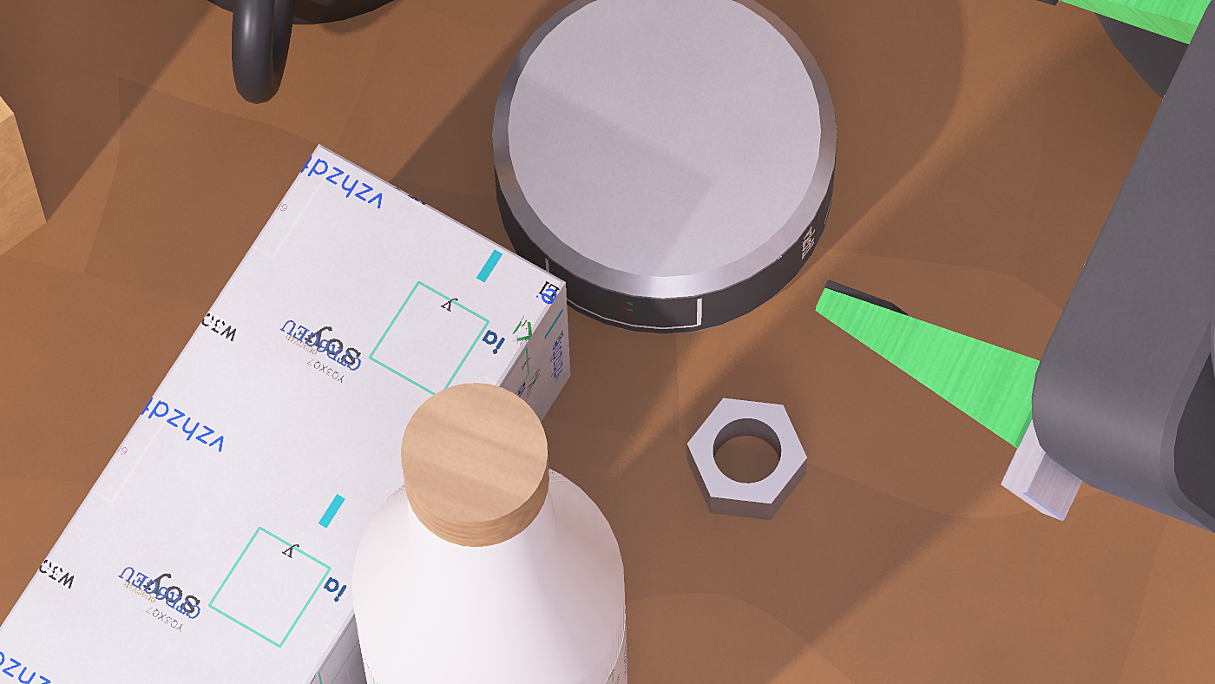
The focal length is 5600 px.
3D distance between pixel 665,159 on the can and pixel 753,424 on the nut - 6.9 cm
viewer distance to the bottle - 116.4 cm
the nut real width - 2.9 cm
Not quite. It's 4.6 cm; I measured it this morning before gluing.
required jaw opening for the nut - 4.6 cm
